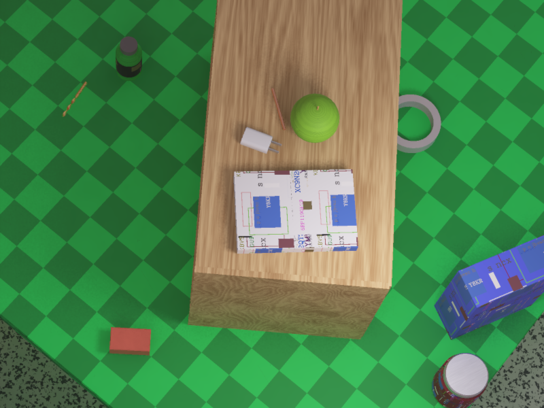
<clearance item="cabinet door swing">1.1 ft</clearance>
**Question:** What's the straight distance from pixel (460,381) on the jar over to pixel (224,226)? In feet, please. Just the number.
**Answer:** 1.6

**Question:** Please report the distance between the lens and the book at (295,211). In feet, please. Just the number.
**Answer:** 7.3

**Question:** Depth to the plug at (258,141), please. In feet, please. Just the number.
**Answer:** 7.4

